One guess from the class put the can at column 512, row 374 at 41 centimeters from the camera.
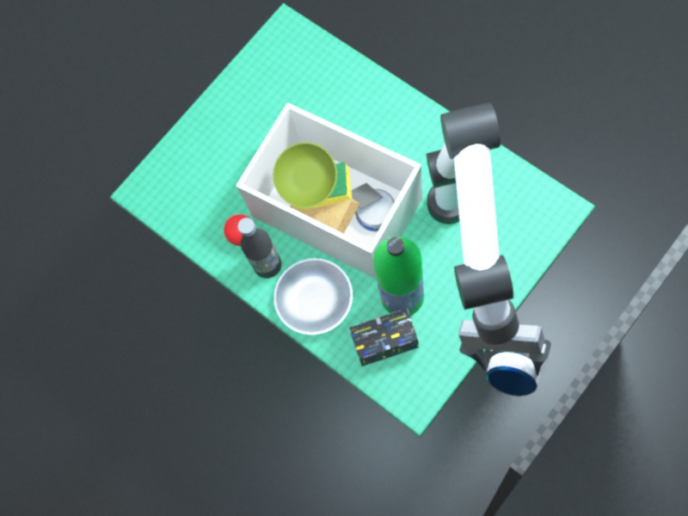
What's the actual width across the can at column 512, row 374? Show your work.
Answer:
Depth ≈ 158.0 cm
Edge pixels: (489, 368), (539, 380)
Size in the image = √((539 − 489)² + (380 − 368)²) = 51 px
Focal length ≈ 970 px
Real size = depth × size in the image ÷ focal length = 158.0 × 51 ÷ 970 = 8.3 cm
